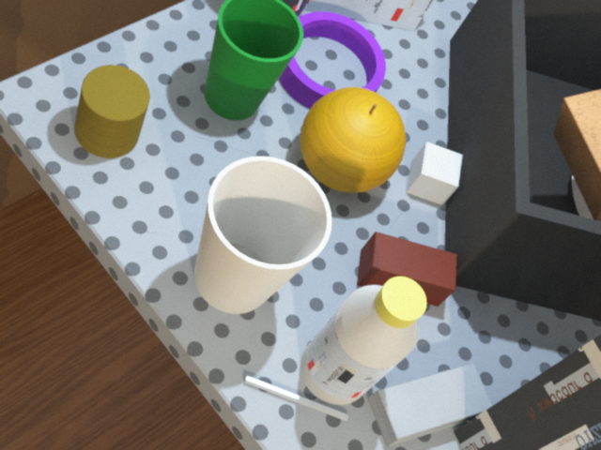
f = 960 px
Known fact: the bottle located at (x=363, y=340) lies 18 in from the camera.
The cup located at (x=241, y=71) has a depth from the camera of 21 in.
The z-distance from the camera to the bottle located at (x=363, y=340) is 18 in.
